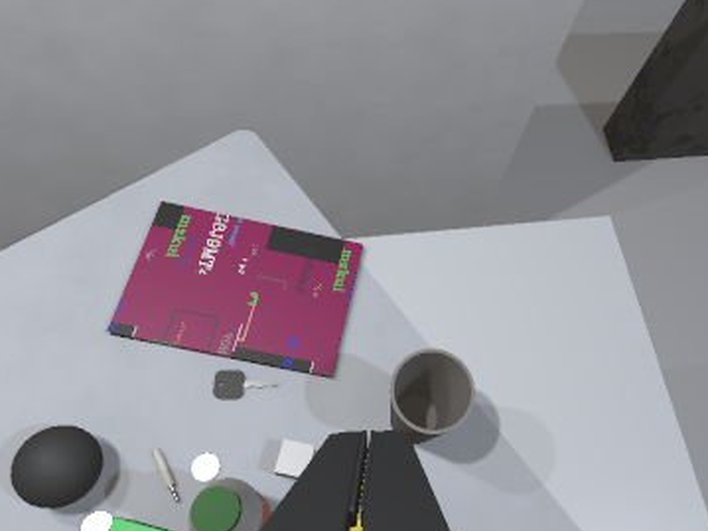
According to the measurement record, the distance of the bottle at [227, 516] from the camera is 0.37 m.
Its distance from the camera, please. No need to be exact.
0.37 m
